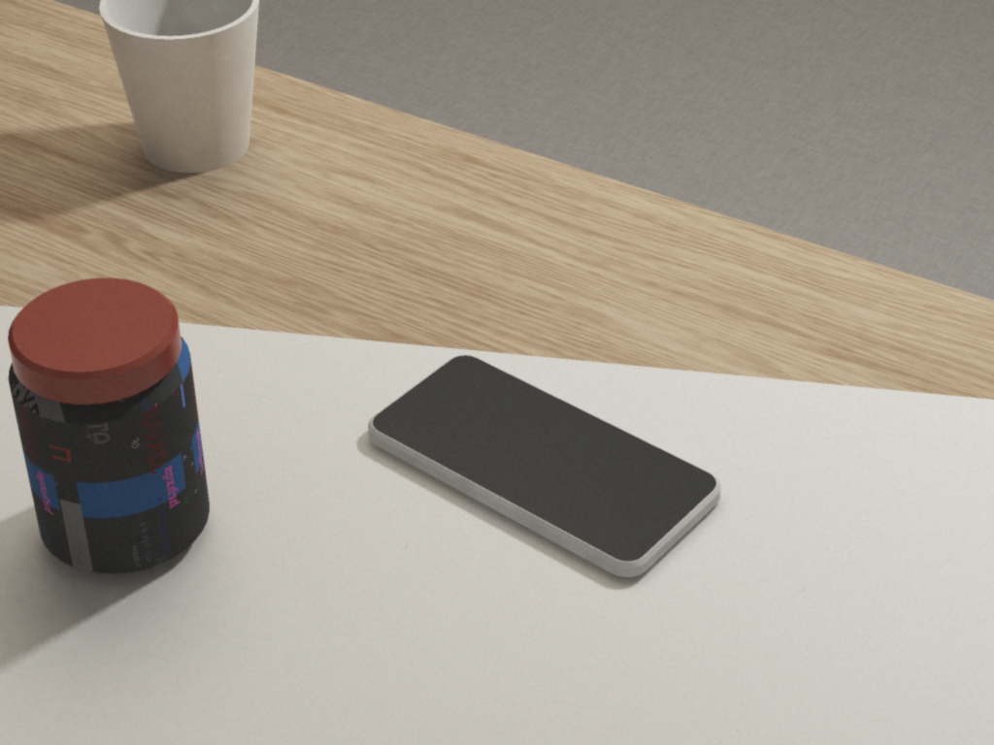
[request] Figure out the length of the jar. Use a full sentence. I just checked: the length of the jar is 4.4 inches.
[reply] The overall length of the jar works out to 4.4 inches.
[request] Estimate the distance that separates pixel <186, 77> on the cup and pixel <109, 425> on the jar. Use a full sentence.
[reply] Measured in 3D, the distance from pixel <186, 77> on the cup to pixel <109, 425> on the jar is 11.3 inches.
